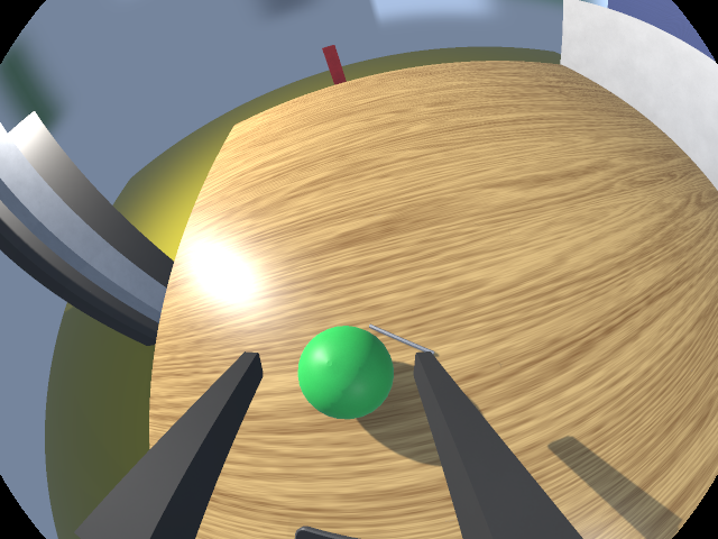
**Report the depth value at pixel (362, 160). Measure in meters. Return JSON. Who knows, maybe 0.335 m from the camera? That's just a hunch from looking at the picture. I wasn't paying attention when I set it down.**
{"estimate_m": 0.352}

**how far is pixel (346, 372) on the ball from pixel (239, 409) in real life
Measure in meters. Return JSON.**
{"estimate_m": 0.066}

